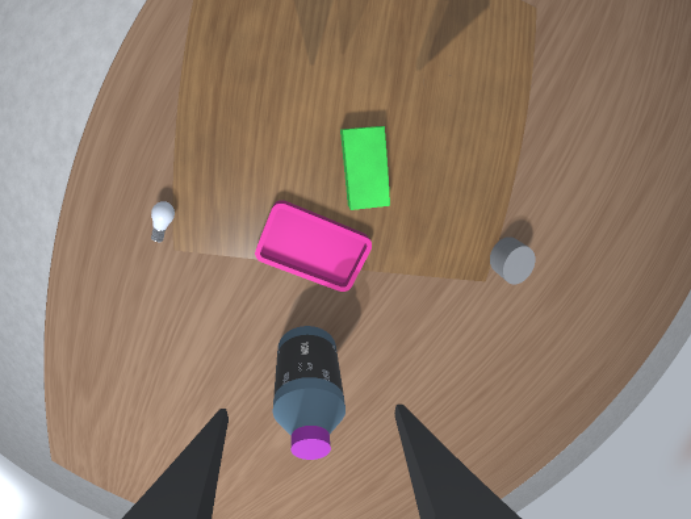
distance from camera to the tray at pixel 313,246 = 28.2 centimeters
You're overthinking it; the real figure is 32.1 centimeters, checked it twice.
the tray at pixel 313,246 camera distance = 32.1 centimeters
